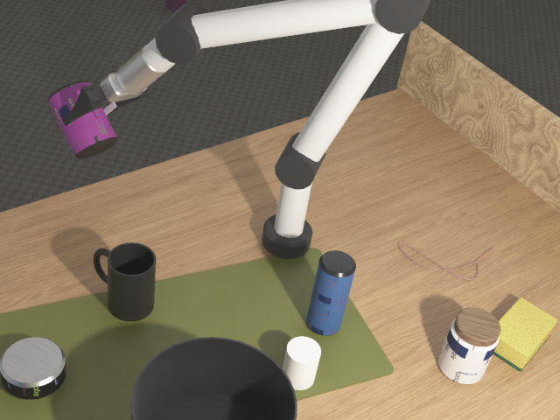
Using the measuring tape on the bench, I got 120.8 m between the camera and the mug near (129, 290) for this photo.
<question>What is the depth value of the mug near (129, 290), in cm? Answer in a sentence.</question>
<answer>That 120.8 m doesn't fit this picture. I'd estimate 120.8 cm.</answer>
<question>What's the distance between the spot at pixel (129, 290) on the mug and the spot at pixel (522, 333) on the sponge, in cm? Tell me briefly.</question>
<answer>About 58.8 cm.</answer>
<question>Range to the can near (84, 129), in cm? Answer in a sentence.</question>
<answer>The depth is 136.1 cm.</answer>
